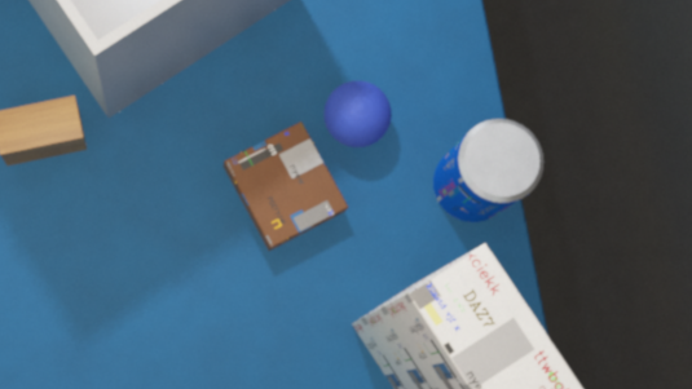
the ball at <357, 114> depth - 47 inches
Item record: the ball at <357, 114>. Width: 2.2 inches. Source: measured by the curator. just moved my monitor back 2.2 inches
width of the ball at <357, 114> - 2.2 inches
